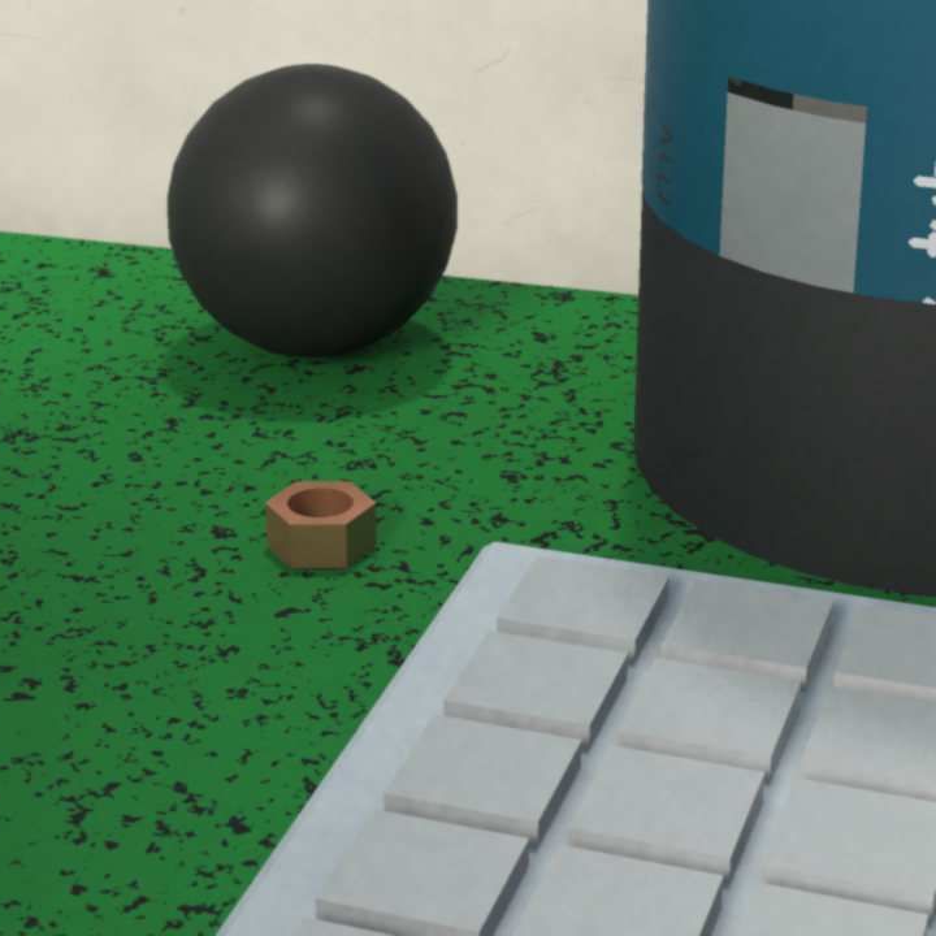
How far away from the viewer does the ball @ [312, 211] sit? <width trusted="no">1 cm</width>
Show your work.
Actual size ≈ 4.4 cm
Edge pixels: (168, 210), (456, 210)
Size in the image = 456 - 168 = 288 px
Focal length ≈ 2460 px
Depth = focal length * actual size / size in the image = 2460 * 4.4 / 288 = 37.6 cm
